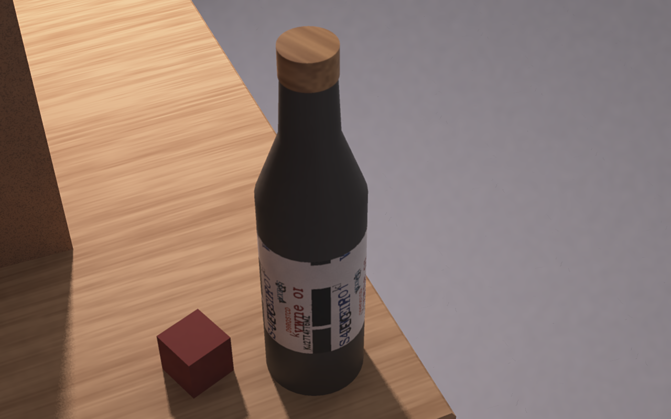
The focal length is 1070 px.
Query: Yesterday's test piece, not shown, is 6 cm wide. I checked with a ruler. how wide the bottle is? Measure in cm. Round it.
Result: The bottle: about 6 cm.
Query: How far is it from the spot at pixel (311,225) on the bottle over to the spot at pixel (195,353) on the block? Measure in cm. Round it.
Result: roughly 13 cm
